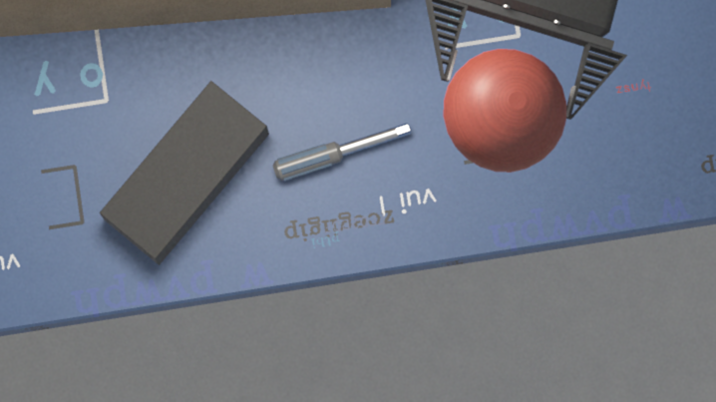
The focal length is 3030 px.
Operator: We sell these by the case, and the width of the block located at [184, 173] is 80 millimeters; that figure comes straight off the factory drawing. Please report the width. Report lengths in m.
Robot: 0.08 m
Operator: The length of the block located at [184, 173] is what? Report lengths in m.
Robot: 0.17 m
